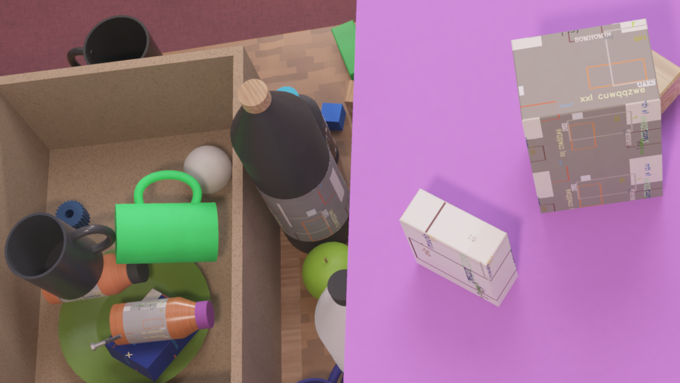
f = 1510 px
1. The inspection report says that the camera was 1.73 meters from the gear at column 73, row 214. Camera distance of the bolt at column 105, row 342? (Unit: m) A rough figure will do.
around 1.58 meters
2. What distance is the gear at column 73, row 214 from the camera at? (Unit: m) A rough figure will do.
1.73 meters
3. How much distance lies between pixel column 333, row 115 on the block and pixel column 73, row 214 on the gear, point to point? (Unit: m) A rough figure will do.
around 0.32 meters
